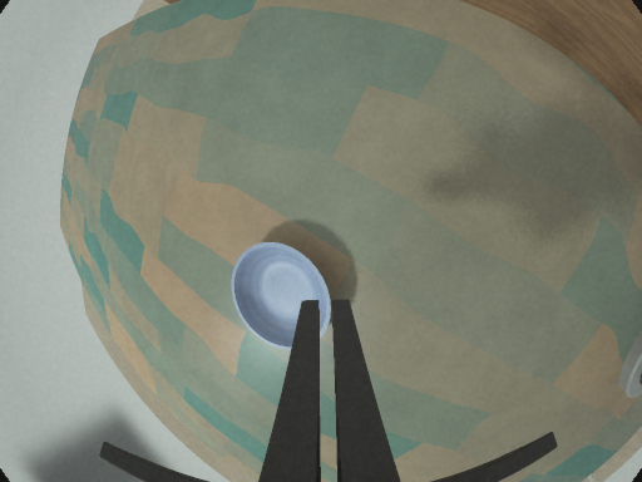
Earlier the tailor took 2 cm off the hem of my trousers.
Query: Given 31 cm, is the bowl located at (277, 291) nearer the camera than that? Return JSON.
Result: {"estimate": true}
